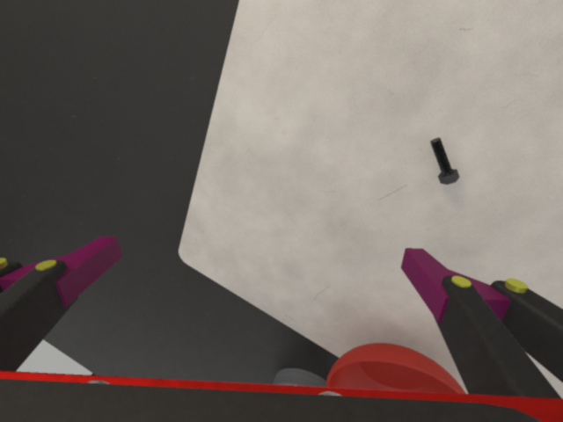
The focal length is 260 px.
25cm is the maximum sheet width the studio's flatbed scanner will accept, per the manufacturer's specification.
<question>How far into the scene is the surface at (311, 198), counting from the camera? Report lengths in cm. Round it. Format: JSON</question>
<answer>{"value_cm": 21}</answer>
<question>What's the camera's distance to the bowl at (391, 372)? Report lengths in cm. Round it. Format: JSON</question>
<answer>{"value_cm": 26}</answer>
